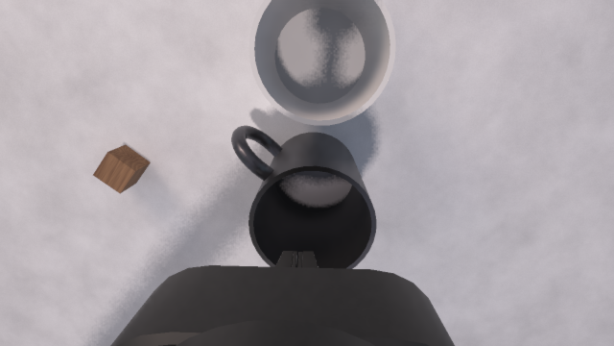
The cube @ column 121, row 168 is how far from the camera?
Around 27.2 cm.

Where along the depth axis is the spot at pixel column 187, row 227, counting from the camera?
Approximately 31.8 cm.

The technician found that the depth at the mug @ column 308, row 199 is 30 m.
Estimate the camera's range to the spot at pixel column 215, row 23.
Depth: 26 cm.

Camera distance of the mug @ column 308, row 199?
30 m can't be right. It looks like about 30.2 cm.

